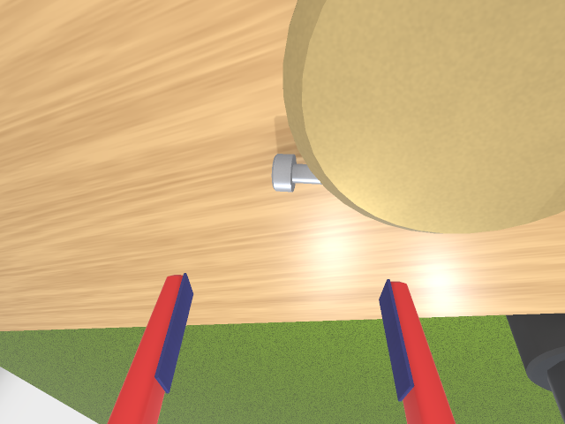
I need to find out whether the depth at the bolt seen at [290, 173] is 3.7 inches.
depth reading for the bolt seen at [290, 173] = 7.6 inches.
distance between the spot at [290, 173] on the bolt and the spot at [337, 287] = 5.3 inches.
